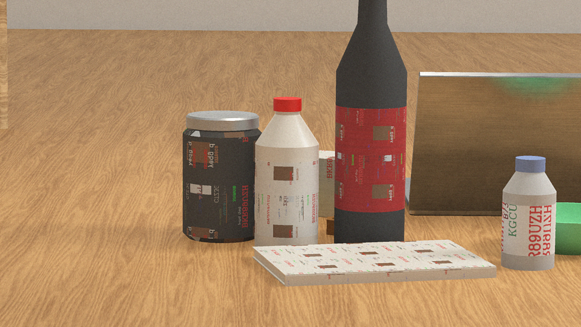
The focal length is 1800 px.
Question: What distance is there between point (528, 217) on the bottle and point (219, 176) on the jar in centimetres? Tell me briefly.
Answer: That's roughly 34 cm.

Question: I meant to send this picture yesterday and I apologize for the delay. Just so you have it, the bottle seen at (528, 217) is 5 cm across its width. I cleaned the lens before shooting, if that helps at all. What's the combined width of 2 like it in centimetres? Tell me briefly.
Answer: Going by the figure you gave, it's 10 cm.

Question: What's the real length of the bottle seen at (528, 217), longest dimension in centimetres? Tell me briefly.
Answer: 11 cm end to end.

